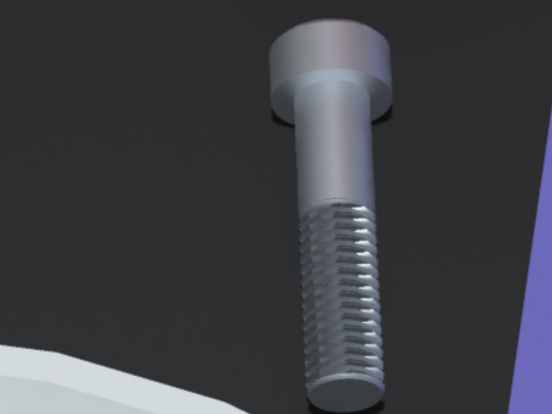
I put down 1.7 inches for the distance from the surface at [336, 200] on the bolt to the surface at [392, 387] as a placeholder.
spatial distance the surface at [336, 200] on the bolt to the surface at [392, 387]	0.8 inches.
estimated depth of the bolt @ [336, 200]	20.2 inches.
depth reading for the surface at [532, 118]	20.8 inches.
